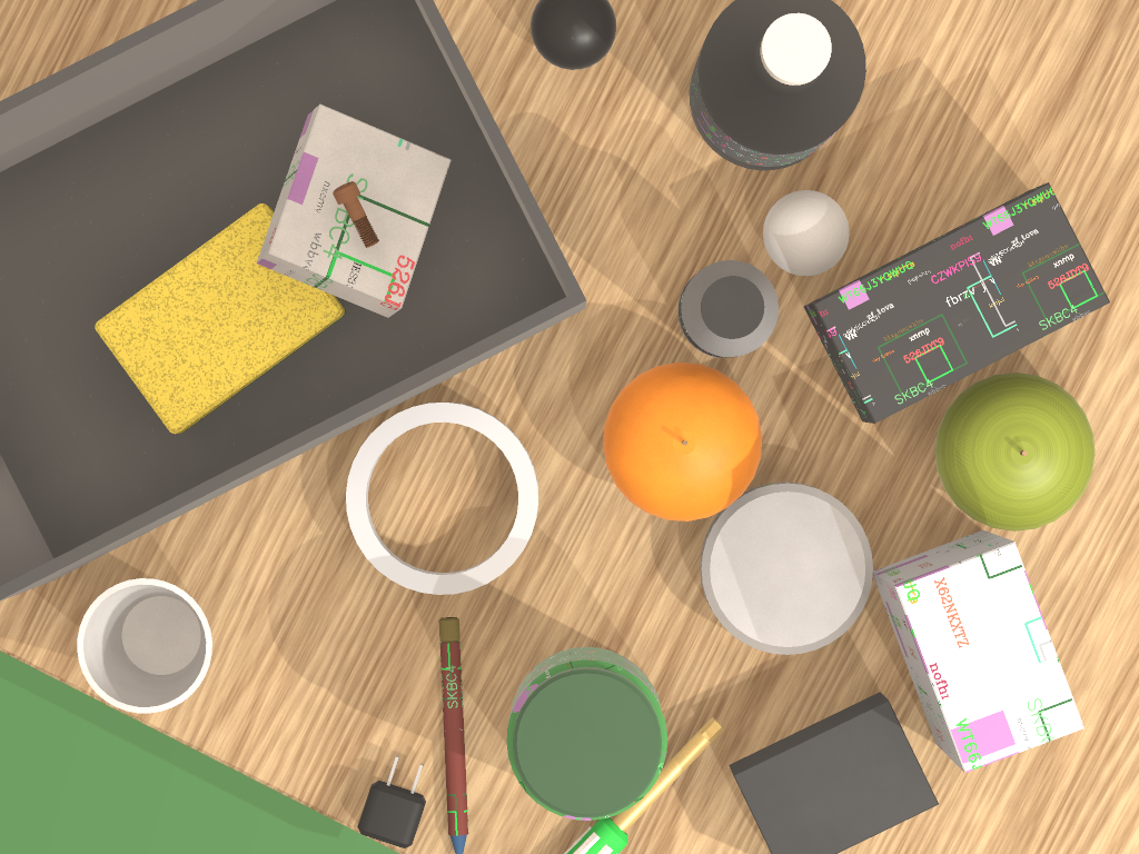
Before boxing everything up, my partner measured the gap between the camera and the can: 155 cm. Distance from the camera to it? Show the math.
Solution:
Distance ≈ 155.0 cm (as stated)
So the depth is 155.0 cm.
